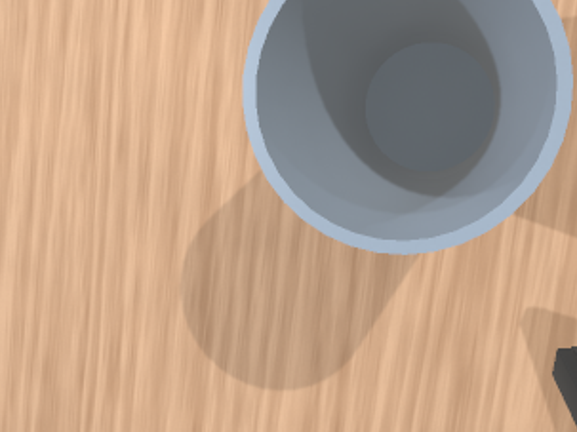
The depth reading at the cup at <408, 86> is 9 inches.
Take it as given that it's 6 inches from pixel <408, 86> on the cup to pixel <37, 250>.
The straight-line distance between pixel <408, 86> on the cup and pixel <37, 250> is 6 inches.
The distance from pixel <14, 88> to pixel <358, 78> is 5 inches.
